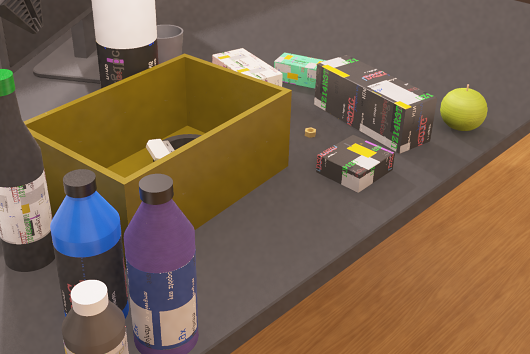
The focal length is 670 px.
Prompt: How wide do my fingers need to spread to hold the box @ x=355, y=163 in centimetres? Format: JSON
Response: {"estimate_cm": 8.7}

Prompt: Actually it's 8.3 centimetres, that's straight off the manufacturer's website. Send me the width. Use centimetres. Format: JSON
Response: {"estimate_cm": 8.3}

